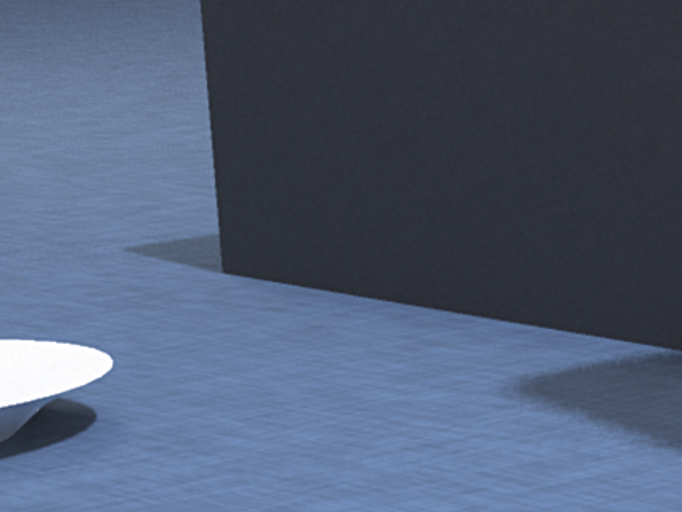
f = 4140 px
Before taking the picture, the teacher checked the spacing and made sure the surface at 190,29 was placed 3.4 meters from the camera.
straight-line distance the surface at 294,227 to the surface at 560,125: 0.2 meters
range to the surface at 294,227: 1.9 meters
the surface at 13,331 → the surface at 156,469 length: 0.4 meters
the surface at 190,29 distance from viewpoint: 3.4 meters
